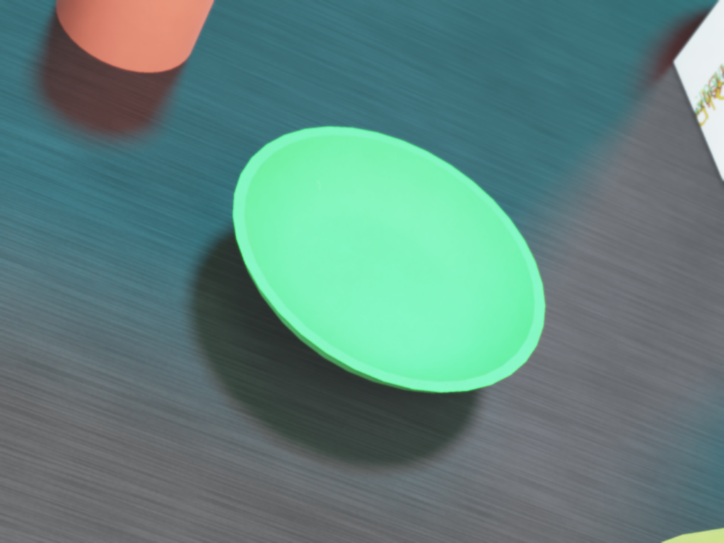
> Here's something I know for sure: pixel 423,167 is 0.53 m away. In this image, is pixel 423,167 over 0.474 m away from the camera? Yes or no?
yes
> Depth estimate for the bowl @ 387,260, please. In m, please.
0.514 m
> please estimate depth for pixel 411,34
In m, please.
0.616 m
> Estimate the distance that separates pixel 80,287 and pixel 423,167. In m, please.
0.137 m
